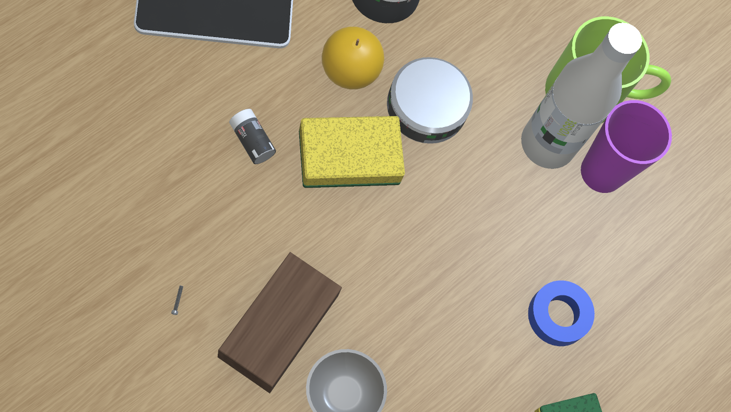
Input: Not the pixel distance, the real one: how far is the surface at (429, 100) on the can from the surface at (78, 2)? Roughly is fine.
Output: 38 centimeters
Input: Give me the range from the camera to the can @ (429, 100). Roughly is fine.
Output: 118 centimeters
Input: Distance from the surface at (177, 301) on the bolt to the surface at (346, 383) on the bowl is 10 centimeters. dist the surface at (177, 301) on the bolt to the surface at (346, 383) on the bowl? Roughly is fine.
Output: 10 centimeters
